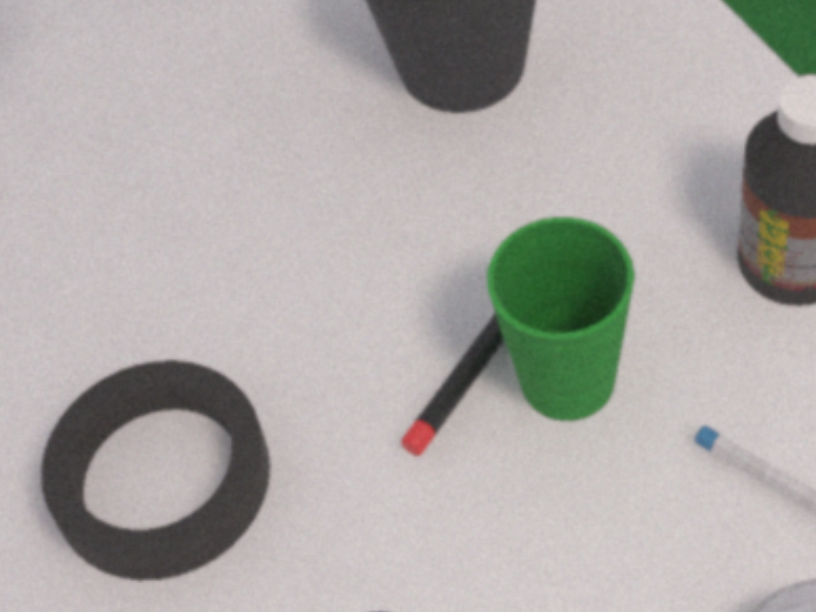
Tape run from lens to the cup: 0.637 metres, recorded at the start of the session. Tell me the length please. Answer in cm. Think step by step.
Distance from the camera = 63.7 cm (your figure)
Opposite edges: (536, 408), (572, 218)
Span in the image = sqrt((572 - 536)^2 + (408 - 218)^2) = 193 px
Focal length: about 1740 px
Physical span = distance from the camera * span in the image / focal length = 63.7 * 193 / 1740 = 7.1 cm
